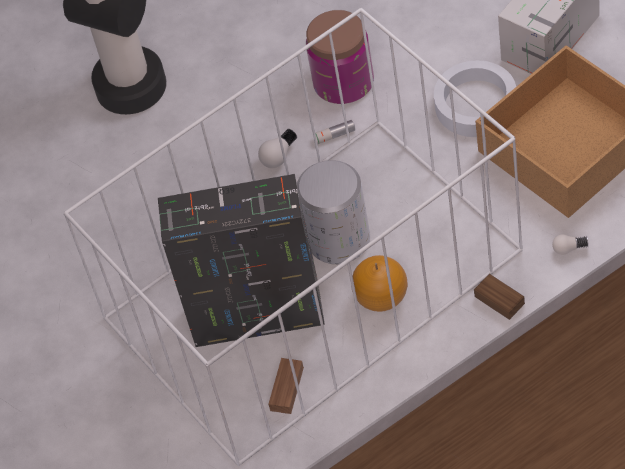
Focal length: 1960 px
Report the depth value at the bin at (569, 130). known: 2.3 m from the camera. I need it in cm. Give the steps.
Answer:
Depth ≈ 230.0 cm (given)
So the depth is 230.0 cm.
